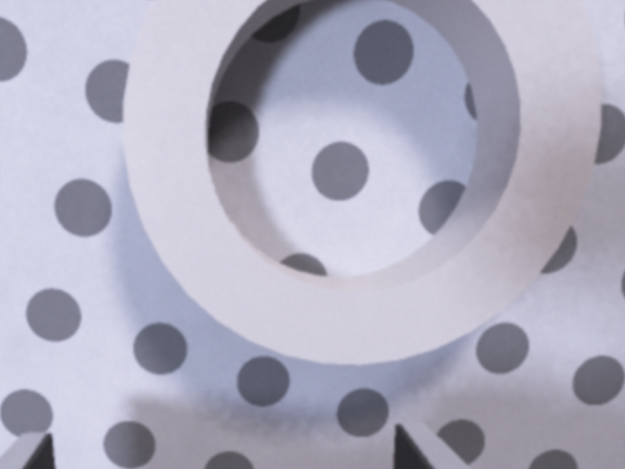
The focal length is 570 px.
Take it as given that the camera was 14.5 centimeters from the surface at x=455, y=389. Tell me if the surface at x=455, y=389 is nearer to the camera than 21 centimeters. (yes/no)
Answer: Yes
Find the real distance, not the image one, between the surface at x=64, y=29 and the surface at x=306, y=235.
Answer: 6.9 centimeters
